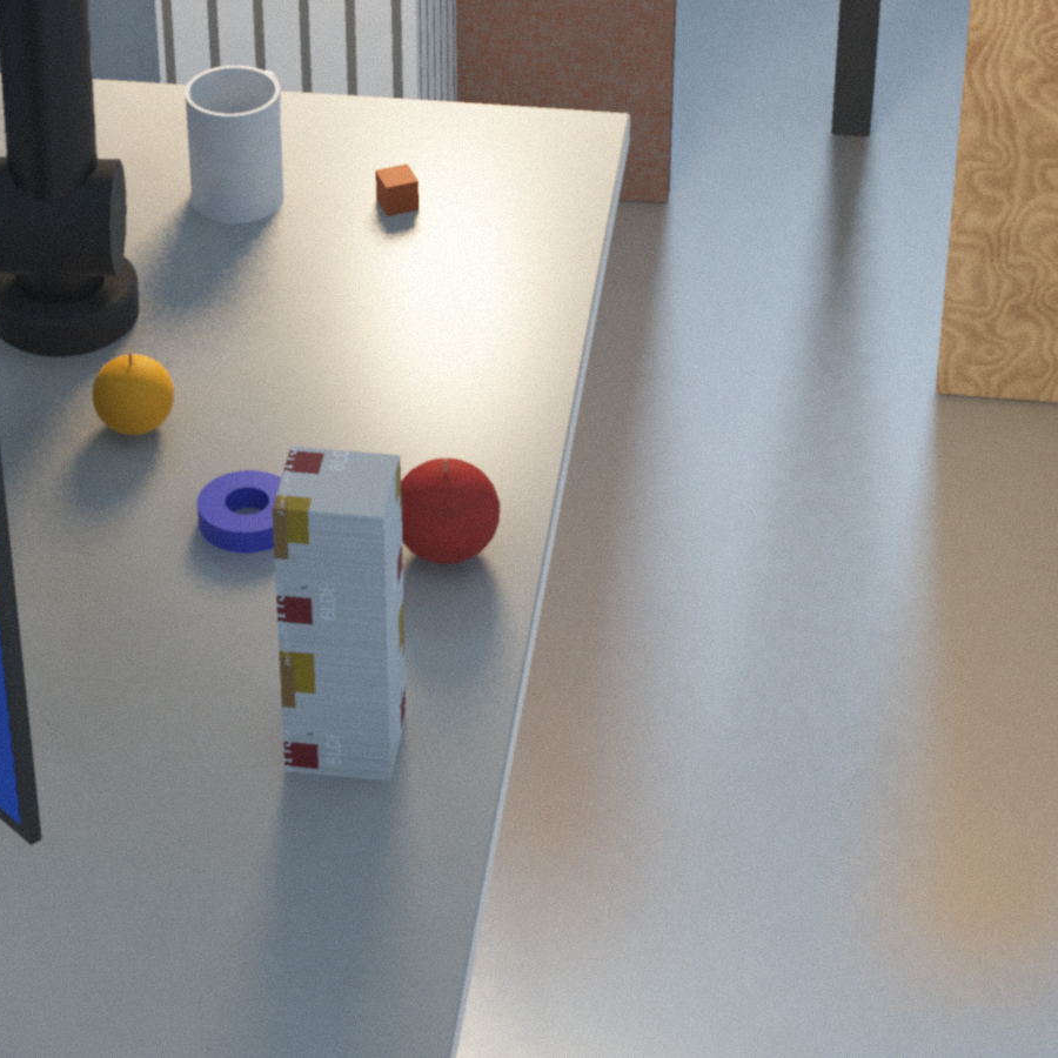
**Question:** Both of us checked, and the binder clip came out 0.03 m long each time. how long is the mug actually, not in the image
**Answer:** 0.13 m

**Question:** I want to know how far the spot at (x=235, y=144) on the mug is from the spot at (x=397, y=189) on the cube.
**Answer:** 0.14 m

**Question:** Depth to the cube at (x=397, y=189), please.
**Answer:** 2.94 m

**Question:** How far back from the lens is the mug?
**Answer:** 2.91 m

